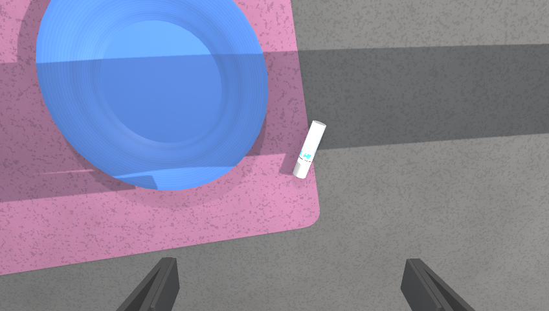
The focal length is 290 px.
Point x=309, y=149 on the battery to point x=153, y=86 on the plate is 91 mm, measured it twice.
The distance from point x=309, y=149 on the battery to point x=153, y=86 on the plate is 91 mm.
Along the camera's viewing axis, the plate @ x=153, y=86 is 156 mm out.
